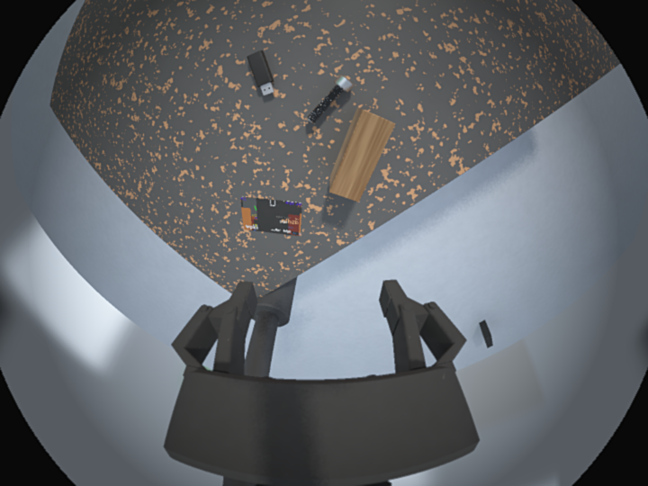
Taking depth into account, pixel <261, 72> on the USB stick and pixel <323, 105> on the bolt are 7.8 centimetres apart.
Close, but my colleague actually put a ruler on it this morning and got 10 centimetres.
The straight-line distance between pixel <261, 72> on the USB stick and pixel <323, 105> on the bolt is 10 centimetres.
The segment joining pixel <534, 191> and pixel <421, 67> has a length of 203.4 centimetres.
